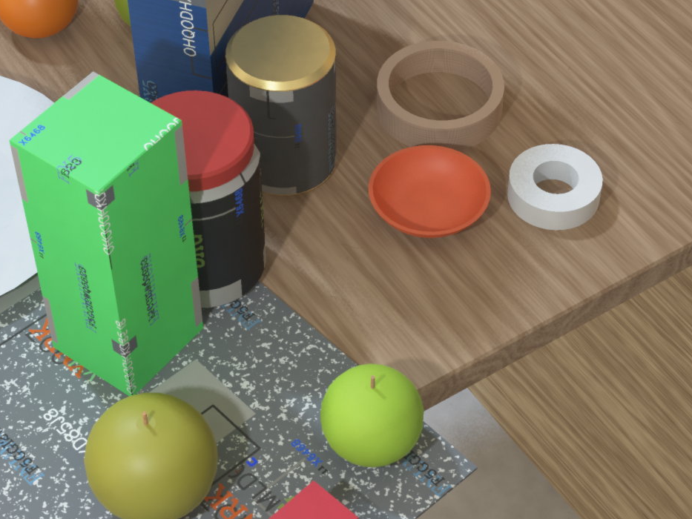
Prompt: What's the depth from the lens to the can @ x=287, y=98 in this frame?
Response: 1.136 meters

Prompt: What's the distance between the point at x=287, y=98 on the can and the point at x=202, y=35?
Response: 0.07 meters

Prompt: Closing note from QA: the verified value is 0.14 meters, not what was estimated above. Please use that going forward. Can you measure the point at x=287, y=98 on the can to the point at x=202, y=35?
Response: 0.14 meters

